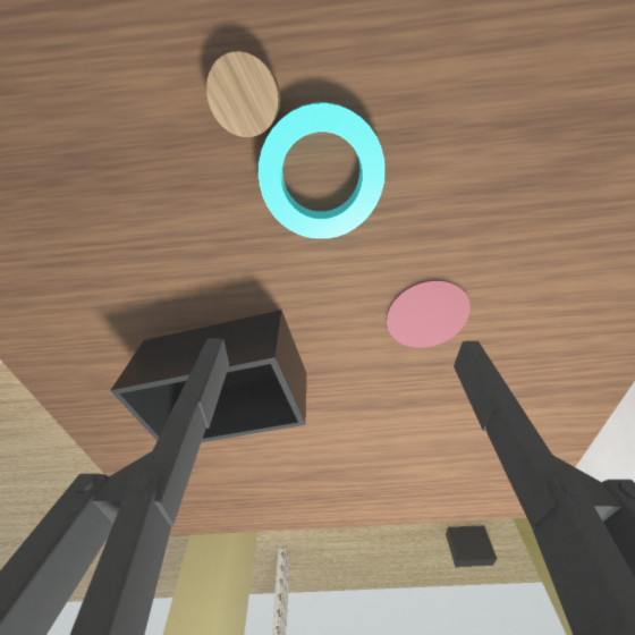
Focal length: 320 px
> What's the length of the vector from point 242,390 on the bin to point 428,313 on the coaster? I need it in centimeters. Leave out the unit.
28.2
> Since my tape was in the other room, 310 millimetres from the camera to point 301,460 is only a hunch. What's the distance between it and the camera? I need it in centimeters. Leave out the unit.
61.4
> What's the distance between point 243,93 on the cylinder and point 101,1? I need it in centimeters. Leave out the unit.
12.1
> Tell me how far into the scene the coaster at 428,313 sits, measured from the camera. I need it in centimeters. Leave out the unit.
41.2
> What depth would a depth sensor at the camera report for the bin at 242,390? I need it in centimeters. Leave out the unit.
47.4
